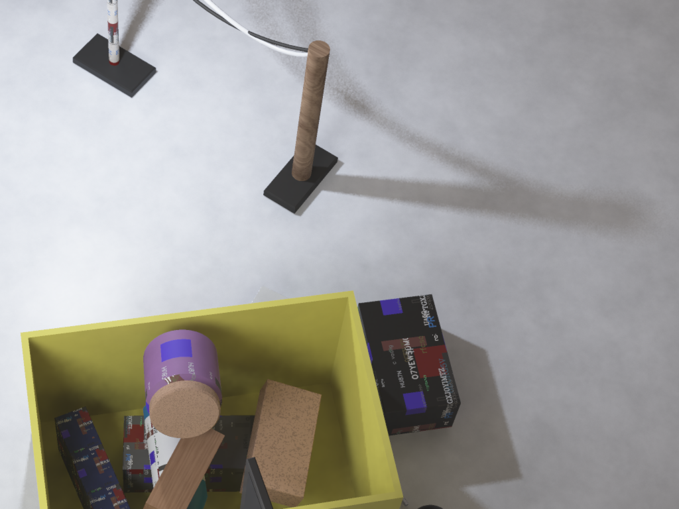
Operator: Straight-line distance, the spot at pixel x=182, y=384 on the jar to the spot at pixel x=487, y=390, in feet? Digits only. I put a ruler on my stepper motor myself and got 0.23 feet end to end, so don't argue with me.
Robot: 1.6
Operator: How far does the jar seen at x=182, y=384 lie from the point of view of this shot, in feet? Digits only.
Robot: 5.3
